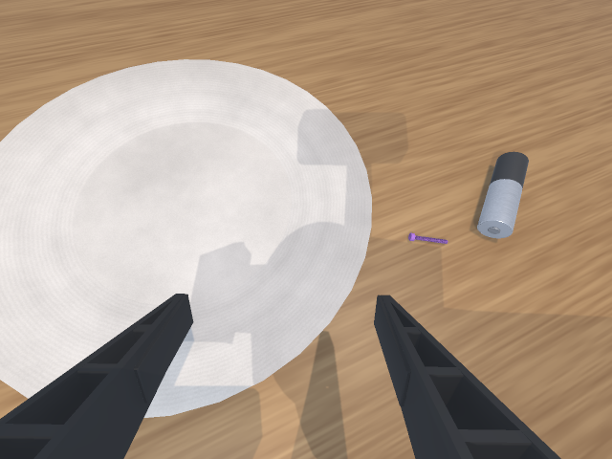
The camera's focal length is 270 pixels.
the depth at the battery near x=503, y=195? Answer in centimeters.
Around 19.6 cm.
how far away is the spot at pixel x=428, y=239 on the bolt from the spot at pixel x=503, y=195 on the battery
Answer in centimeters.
Around 6.2 cm, point to point.
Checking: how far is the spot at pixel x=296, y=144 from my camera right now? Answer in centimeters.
I'd say 21.5 cm.
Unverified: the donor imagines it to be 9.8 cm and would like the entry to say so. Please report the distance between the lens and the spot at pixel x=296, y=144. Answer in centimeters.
It's roughly 21.5 cm from the lens.
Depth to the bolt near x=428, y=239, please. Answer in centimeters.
Roughly 19.5 cm from the viewpoint.
